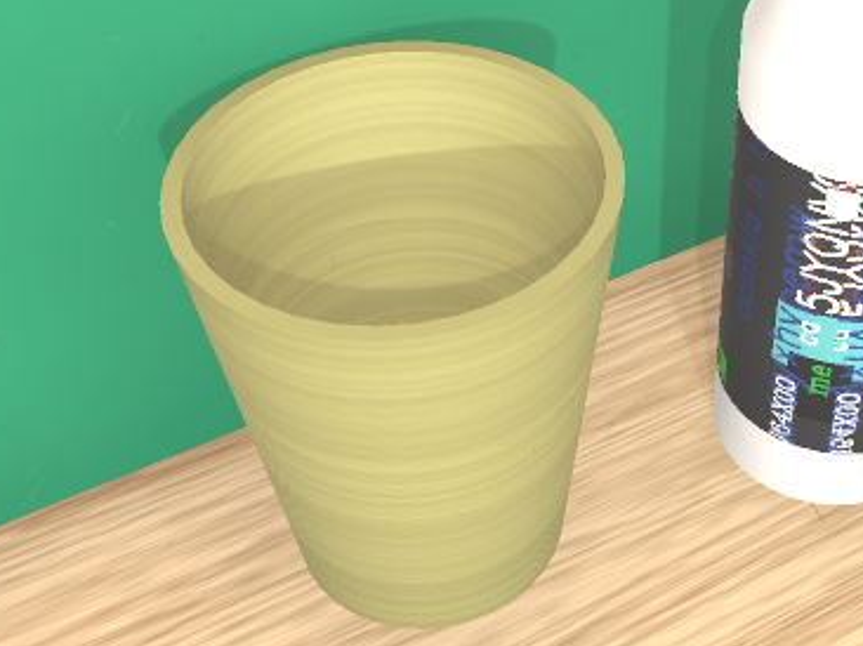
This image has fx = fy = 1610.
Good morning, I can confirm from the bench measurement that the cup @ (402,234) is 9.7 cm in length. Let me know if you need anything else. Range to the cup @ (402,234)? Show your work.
Real span = 9.7 cm (your figure)
Opposite edges: (331, 49), (549, 556)
Apparent span = sqrt((549 - 331)^2 + (556 - 49)^2) = 552 px
Distance = focal length * real span / apparent span = 1610 * 9.7 / 552 = 28.3 cm
